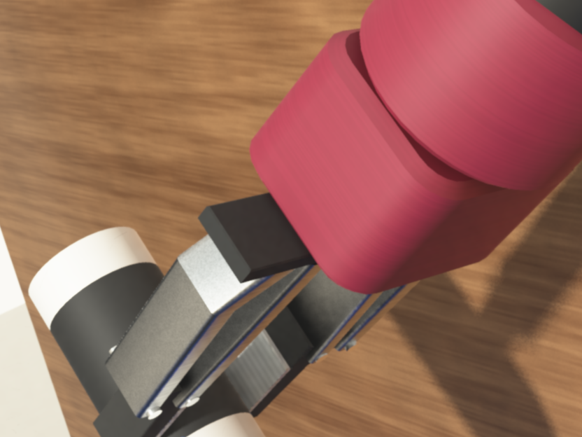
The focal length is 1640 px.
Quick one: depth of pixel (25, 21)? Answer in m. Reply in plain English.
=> Measured from the camera, pixel (25, 21) is 0.932 metres away.
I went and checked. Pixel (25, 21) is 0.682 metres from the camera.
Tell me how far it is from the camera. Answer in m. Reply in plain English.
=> The camera is separated from pixel (25, 21) by 0.682 metres.
